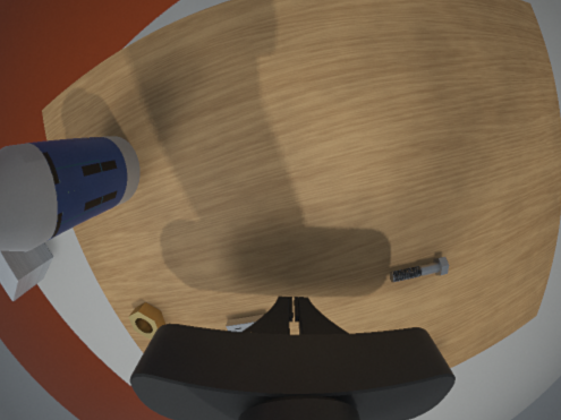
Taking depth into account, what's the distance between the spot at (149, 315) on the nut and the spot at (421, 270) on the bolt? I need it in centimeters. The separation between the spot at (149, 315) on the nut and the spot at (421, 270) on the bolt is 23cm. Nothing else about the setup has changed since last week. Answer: 23cm
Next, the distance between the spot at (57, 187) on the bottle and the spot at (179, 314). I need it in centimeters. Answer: 15.4cm
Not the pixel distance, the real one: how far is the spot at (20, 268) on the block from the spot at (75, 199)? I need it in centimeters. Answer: 16.5cm
